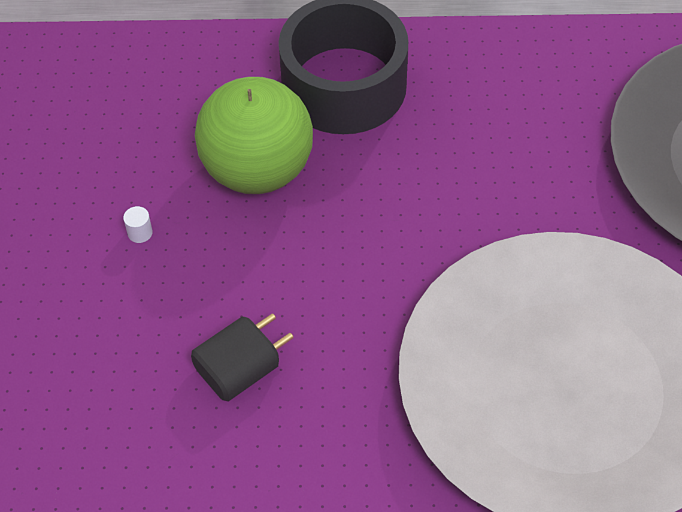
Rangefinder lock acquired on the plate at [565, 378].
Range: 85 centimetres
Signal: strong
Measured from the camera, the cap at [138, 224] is 90.3 centimetres away.
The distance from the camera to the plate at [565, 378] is 85 centimetres.
